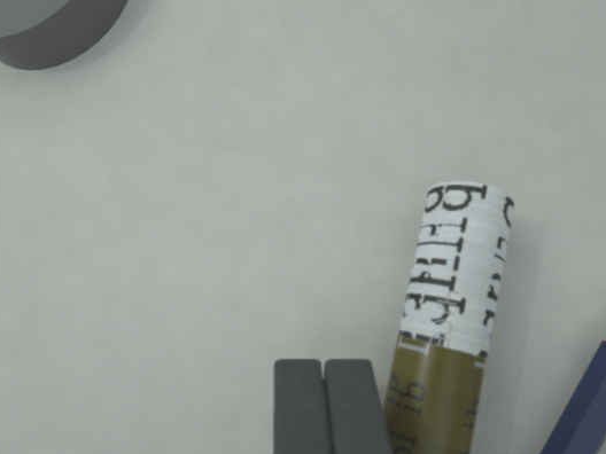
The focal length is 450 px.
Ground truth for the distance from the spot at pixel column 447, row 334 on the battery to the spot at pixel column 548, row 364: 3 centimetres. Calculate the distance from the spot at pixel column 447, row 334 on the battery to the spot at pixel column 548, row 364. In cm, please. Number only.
3
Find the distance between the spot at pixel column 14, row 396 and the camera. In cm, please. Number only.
11.9
